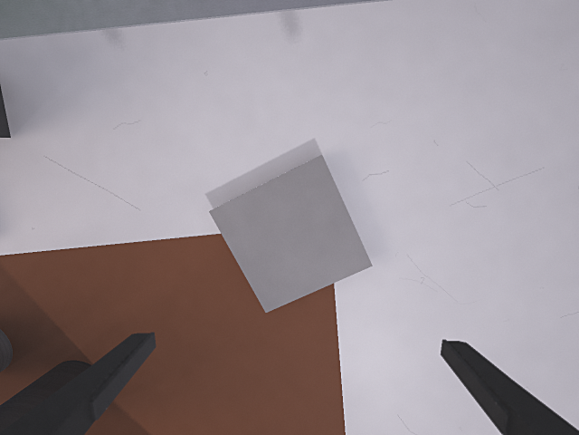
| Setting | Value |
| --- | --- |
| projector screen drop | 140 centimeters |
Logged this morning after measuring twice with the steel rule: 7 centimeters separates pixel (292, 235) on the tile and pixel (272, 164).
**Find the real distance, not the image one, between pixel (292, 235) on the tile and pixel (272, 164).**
I get 7 centimeters.

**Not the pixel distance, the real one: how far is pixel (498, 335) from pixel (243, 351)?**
27.9 centimeters

